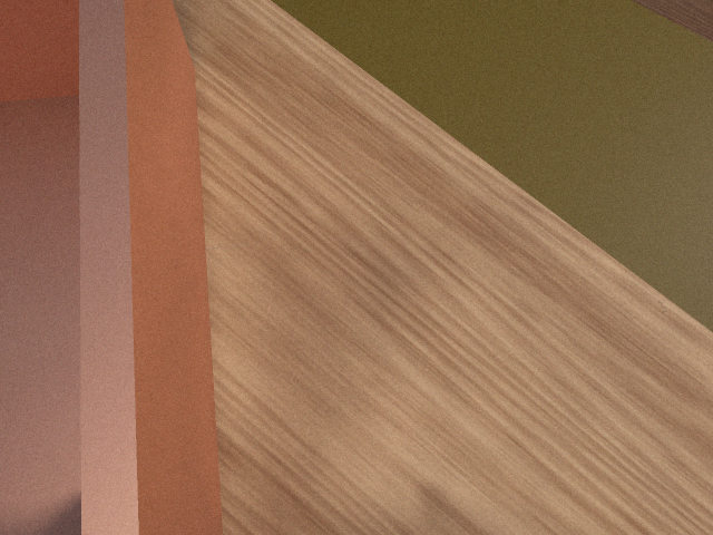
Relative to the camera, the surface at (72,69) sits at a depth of 174 mm.
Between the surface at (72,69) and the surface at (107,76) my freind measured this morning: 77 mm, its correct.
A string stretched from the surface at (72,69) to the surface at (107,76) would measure 77 mm.
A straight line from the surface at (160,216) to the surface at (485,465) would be 102 mm long.
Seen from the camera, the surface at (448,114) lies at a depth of 201 mm.
